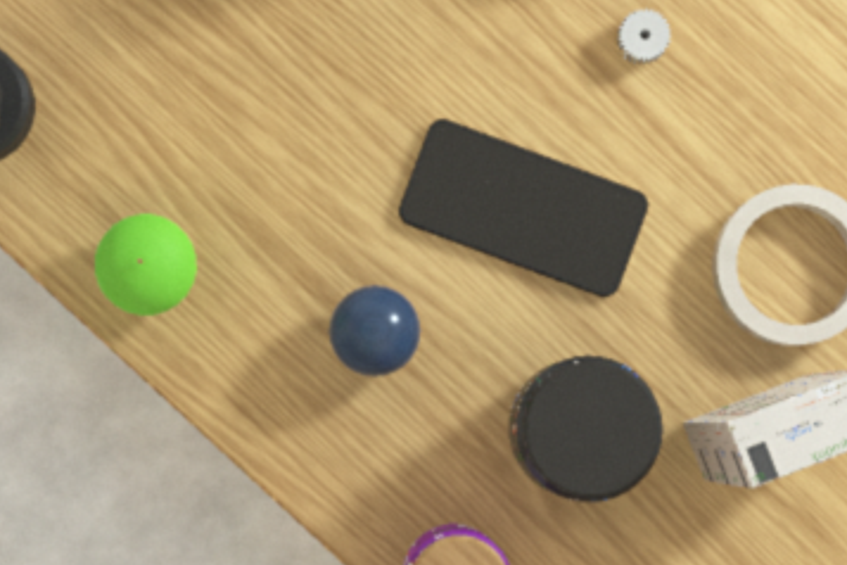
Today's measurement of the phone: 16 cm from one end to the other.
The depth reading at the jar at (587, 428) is 152 cm.
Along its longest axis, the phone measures 16 cm.
